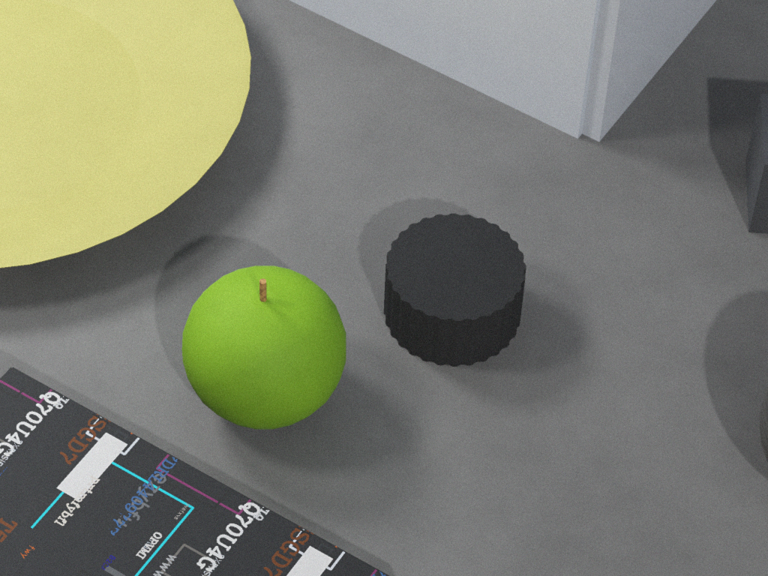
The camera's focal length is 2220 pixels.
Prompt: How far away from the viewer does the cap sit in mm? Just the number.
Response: 835

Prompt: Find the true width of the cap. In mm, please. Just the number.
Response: 52

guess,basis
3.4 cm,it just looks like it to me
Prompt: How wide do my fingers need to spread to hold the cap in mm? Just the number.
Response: 52

